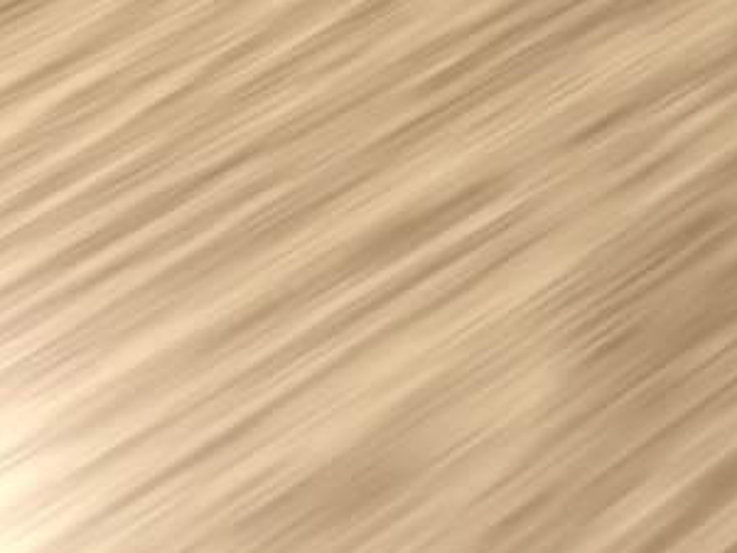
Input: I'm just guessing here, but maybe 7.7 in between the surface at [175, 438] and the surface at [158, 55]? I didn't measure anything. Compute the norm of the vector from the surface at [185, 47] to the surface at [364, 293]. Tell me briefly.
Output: 3.2 in or so.
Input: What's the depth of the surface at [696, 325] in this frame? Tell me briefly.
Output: The camera is 9.8 in from the surface at [696, 325].
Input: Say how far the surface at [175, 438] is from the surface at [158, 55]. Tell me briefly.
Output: It's about 4.1 in.
